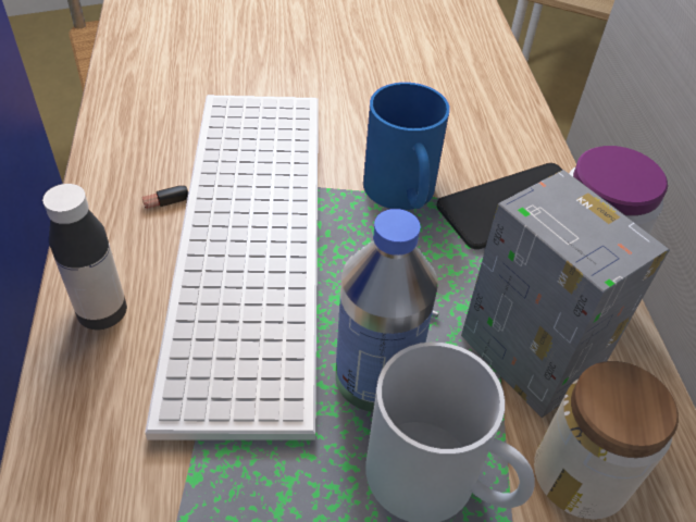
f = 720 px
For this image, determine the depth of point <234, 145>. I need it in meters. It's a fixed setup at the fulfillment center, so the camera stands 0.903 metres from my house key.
0.774

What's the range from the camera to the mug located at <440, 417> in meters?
0.563

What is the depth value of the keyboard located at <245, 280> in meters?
0.653

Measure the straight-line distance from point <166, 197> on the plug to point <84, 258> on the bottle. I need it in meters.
0.176

